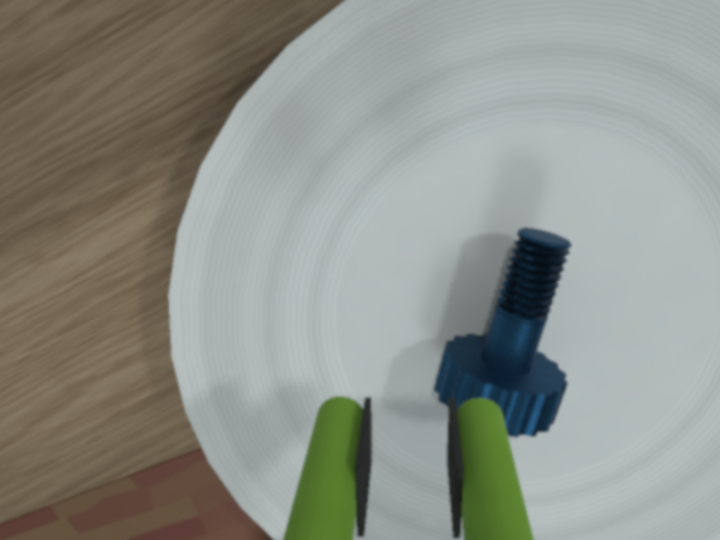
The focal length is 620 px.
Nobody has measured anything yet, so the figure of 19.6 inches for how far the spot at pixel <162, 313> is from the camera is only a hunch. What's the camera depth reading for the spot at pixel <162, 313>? about 8.2 inches
